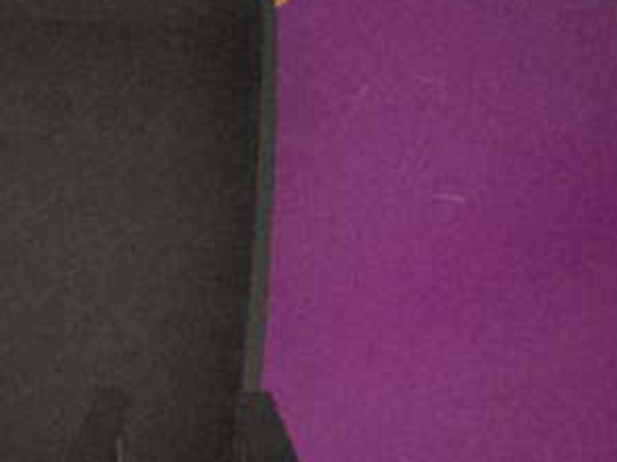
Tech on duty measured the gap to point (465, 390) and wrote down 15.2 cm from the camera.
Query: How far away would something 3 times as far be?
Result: 45.6 cm
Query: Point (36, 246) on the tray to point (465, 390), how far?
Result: Approximately 13.1 cm
